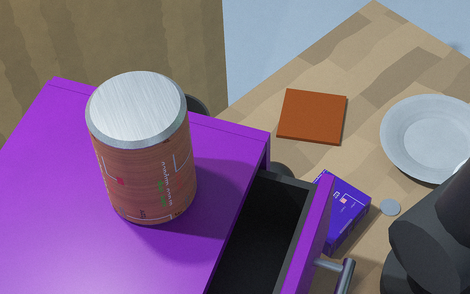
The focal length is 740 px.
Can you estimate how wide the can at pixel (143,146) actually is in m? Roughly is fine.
0.07 m wide.

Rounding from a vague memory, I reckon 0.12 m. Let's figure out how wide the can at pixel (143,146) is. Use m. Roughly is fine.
Around 0.07 m across.

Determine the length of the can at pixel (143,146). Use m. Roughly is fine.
That's around 0.13 m.

